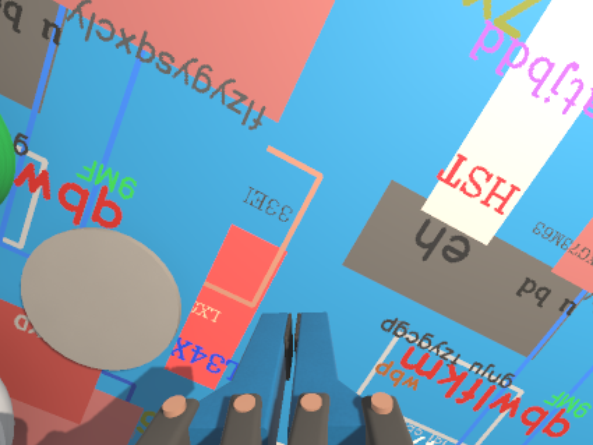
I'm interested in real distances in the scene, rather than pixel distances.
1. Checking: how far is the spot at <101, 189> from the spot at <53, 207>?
Straight line: 1.2 inches.
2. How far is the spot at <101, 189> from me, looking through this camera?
Its depth is about 7.6 inches.
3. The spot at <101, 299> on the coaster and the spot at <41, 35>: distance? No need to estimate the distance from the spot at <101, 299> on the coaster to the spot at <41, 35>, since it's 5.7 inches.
Straight line: 5.7 inches.
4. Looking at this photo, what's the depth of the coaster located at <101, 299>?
8.2 inches from the camera.
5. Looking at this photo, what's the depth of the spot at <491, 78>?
6.3 inches from the camera.
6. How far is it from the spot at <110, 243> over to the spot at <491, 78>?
9 inches
